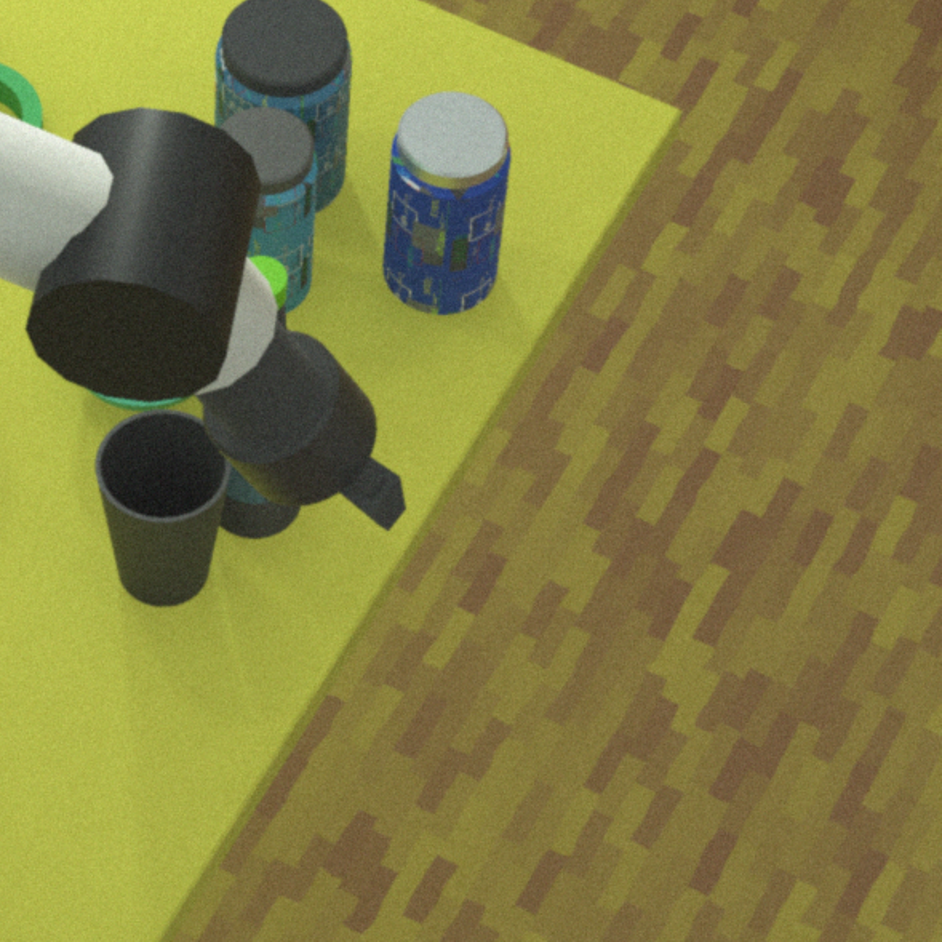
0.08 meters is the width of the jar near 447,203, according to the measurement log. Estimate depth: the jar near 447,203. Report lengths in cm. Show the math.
Actual size ≈ 8.0 cm (given)
Edges: (387, 196), (503, 209)
Apparent size = √((503 - 387)² + (209 - 196)²) = 117 px
Focal length ≈ 3630 px
Distance = focal length × actual size / apparent size = 3630 × 8.0 / 117 = 248.2 cm
